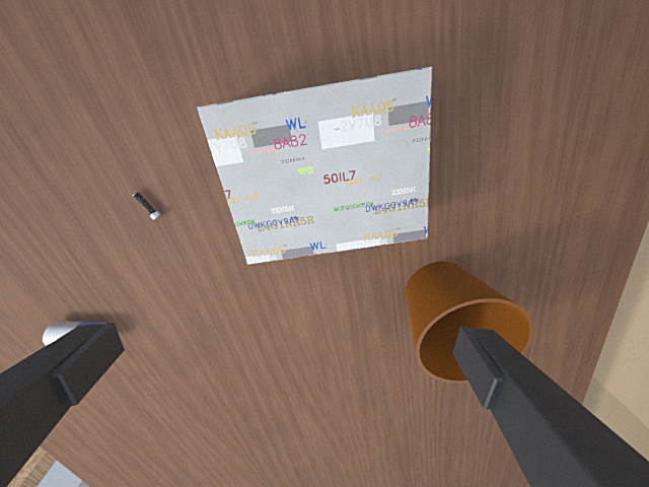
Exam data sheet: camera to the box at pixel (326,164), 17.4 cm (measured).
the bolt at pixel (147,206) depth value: 22.7 cm.
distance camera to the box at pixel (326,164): 17.4 cm.
